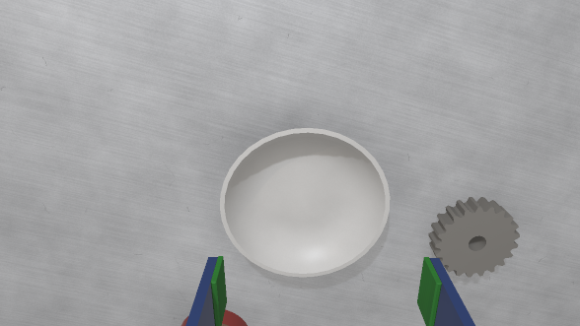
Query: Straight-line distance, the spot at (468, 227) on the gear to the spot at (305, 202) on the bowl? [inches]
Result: ~4.5 in
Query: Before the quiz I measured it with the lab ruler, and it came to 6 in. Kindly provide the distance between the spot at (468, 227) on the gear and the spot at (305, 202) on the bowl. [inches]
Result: 6 in
